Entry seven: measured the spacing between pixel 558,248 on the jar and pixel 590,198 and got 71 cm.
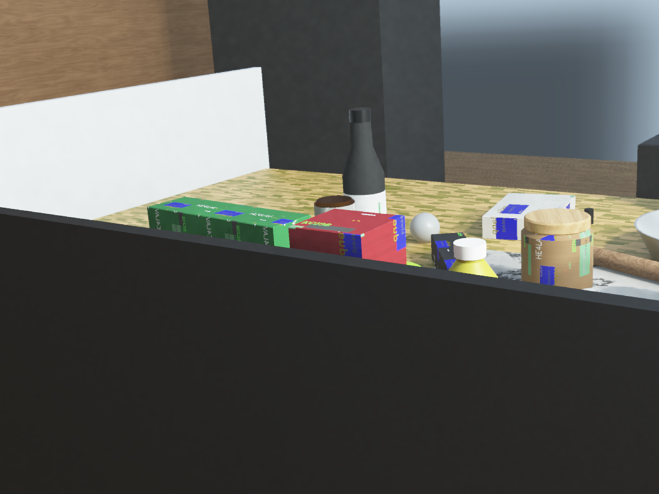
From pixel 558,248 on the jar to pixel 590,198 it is 71 cm.
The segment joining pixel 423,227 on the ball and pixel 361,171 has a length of 23 cm.
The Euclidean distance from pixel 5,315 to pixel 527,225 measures 72.8 cm.
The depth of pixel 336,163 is 410.5 cm.
